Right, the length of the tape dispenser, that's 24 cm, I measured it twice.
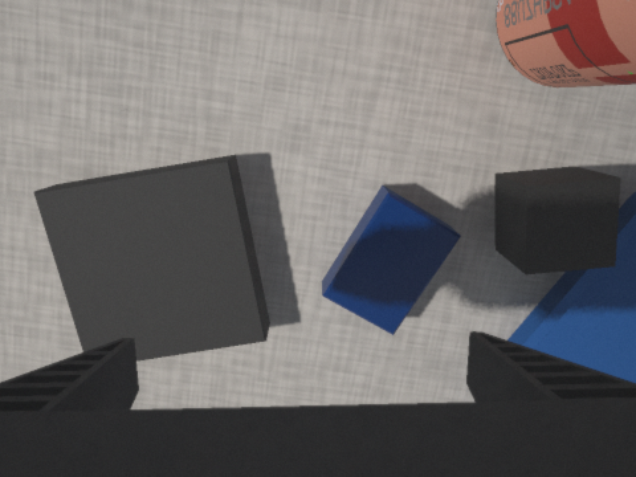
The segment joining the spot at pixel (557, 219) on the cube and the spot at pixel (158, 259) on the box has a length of 17.9 cm.
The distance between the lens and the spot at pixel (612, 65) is 16.9 cm.
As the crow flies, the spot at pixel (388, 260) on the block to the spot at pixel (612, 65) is 11.8 cm.
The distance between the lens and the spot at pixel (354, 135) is 25.2 cm.
